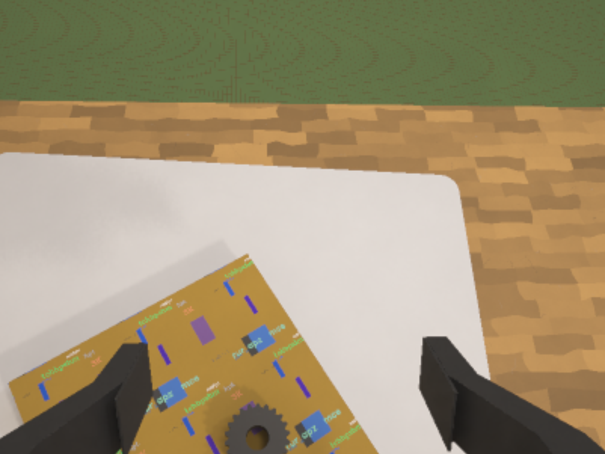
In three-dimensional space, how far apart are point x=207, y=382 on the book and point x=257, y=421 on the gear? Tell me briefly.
Approximately 4.3 cm.
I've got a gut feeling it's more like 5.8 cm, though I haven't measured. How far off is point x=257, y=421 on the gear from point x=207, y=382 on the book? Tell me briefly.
Approximately 4.3 cm.
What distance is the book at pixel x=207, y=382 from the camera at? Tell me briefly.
Roughly 29.7 cm from the viewpoint.
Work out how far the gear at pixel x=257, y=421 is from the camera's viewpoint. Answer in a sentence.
It's roughly 27.5 cm from the lens.
